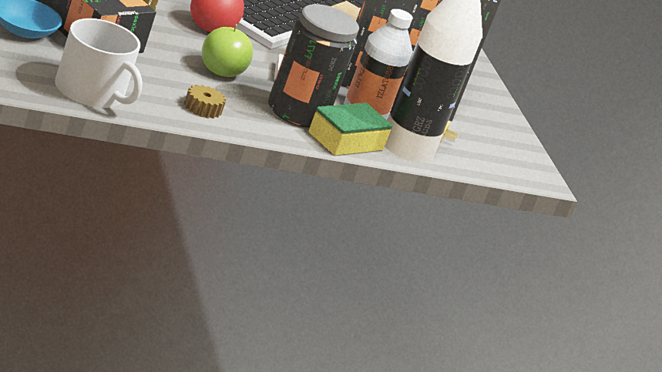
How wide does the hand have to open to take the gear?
Maybe 0.05 m.

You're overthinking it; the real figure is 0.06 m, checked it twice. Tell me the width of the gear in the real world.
It's 0.06 m, as stated.

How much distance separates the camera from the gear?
The depth is 2.96 m.

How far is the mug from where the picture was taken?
That's 2.85 m.

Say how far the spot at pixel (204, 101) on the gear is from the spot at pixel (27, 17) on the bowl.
It comes to 0.34 m.

